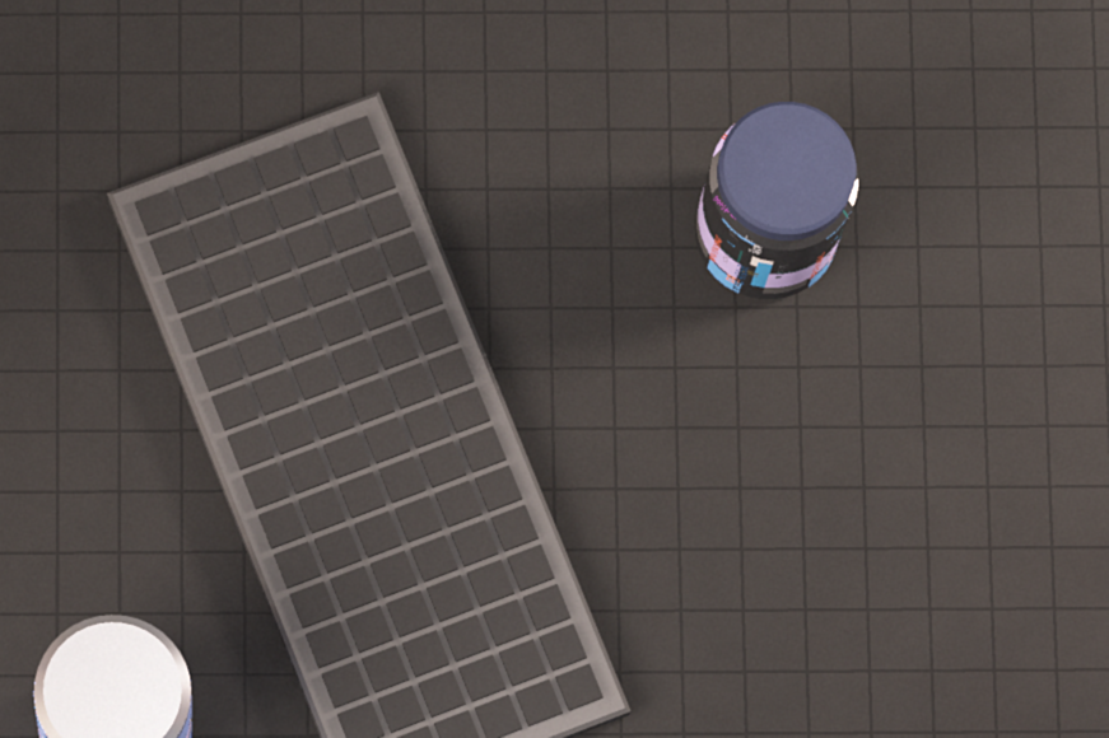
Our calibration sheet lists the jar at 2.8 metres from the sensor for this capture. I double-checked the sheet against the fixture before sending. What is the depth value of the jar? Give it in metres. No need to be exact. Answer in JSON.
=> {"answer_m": 2.8}
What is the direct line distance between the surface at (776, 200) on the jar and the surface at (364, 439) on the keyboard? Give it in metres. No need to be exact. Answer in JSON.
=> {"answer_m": 0.2}
